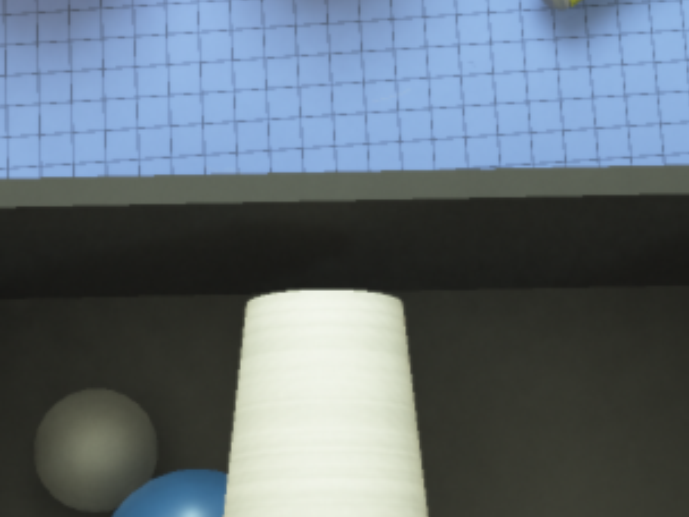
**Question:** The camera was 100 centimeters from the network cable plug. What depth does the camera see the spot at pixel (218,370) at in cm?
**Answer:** 90.2 centimeters

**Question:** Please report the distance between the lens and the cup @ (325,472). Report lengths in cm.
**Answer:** 77.4 centimeters

